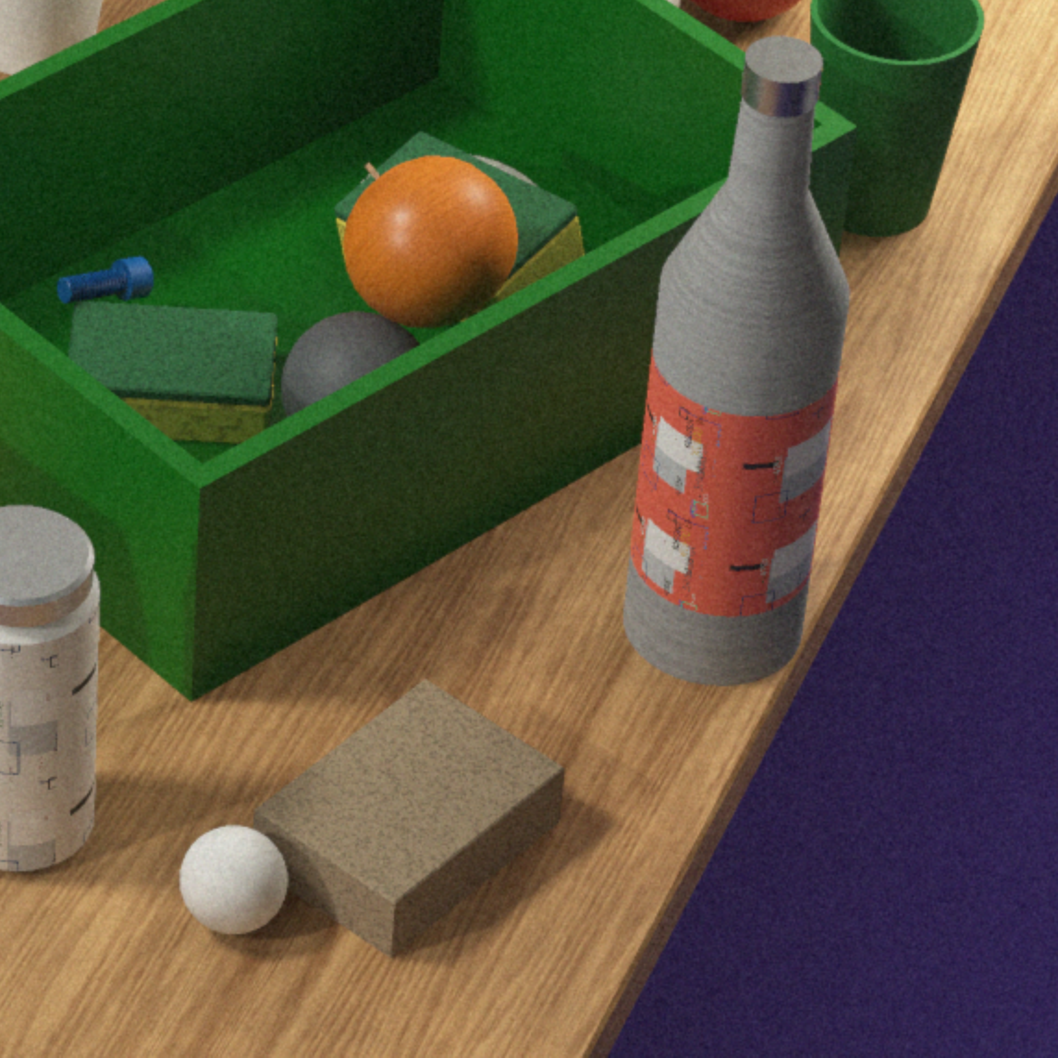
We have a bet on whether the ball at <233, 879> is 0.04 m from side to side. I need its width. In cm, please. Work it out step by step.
Distance ≈ 207.5 cm
Opposite edges: (180, 879), (285, 879)
Size in the image = 285 - 180 = 105 px
Focal length ≈ 5270 px
True size = distance * size in the image / focal length = 207.5 * 105 / 5270 = 4.1 cm
